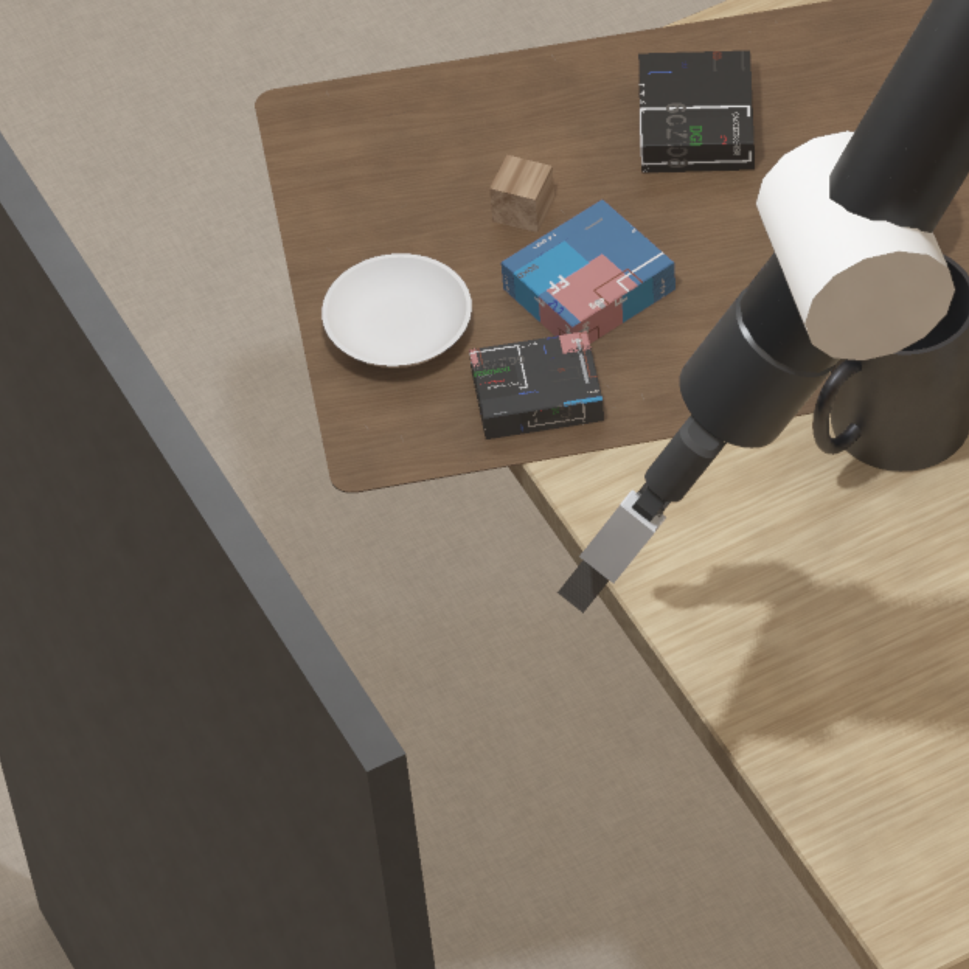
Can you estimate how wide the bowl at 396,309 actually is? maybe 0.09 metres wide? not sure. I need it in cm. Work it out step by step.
Distance ~ 268.0 cm
Edge pixels: (323, 321), (469, 300)
Span in the image = sqrt((469 - 323)**2 + (321 - 300)**2) = 148 px
Focal length ~ 4270 px
Physical span = distance * span in the image / focal length = 268.0 * 148 / 4270 = 9.3 cm
